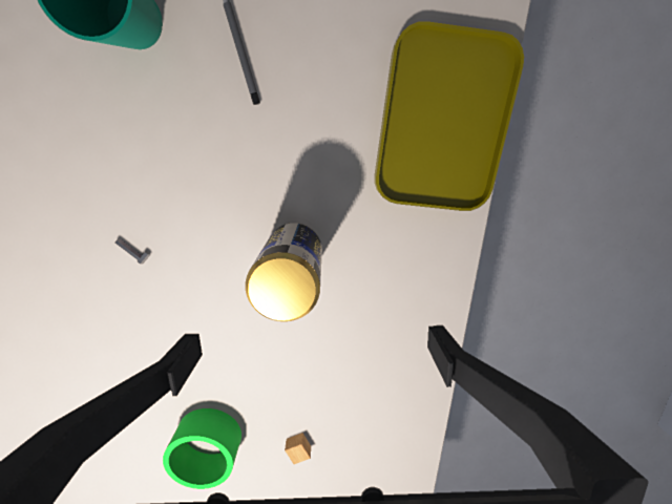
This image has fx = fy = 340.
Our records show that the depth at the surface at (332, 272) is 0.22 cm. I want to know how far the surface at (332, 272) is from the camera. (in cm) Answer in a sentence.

About 42.3 cm, going by the photo. Is 0.22 cm a typo?

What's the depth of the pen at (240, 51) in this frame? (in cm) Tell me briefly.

Depth: 34.1 cm.

